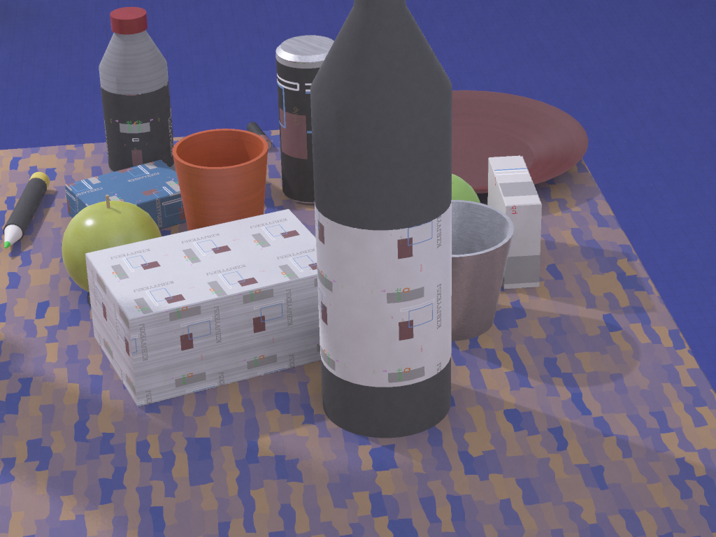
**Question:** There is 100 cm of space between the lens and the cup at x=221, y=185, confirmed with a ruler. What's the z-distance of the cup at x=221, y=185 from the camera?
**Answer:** It's 100 cm away.

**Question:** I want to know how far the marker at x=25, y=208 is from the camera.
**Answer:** The depth is 109.9 cm.

